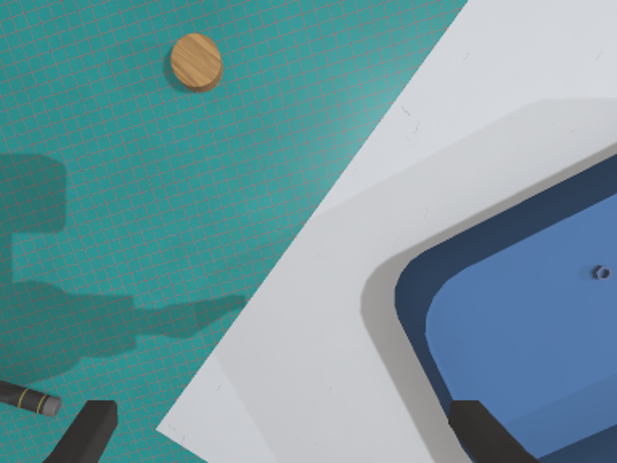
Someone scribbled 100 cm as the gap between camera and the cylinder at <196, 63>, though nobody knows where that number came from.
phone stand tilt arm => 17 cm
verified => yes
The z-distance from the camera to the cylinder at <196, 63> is 29 cm.
